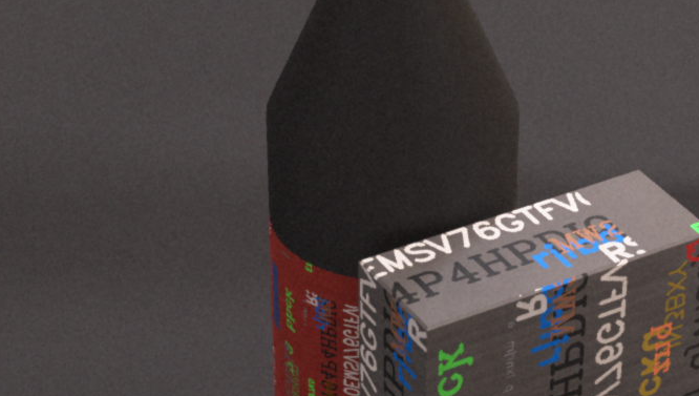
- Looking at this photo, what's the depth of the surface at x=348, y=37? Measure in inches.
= 28
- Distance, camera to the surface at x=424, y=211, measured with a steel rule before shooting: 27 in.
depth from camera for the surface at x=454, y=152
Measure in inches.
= 26.8
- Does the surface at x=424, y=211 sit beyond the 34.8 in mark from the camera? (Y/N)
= N
